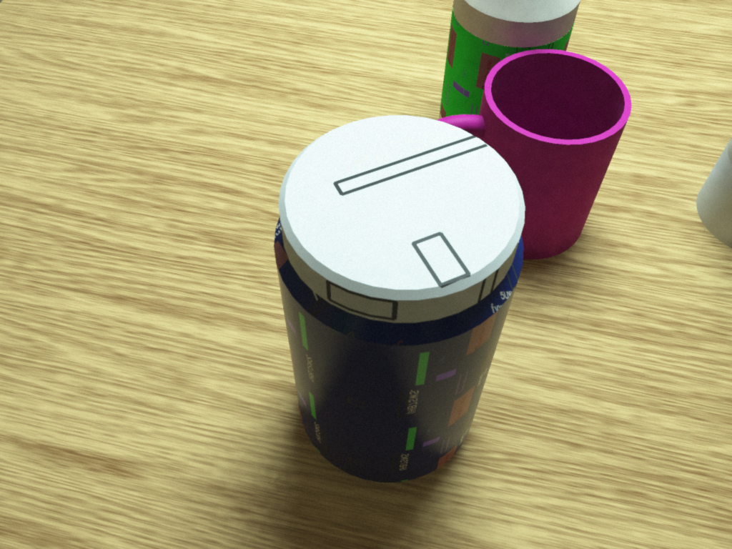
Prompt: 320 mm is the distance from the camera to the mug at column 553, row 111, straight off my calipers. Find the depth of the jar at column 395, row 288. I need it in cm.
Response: 16.1

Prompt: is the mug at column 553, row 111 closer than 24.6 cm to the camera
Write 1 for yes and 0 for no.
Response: 0

